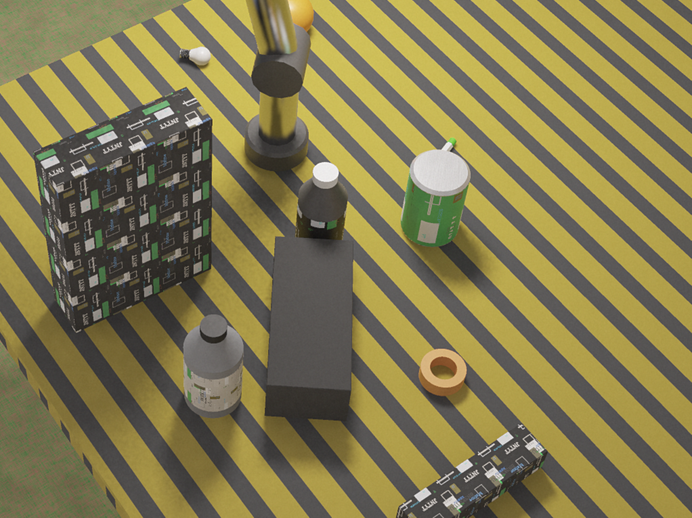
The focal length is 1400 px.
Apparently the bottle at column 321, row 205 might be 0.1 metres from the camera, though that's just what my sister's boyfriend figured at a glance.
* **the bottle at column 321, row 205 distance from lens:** 1.7 metres
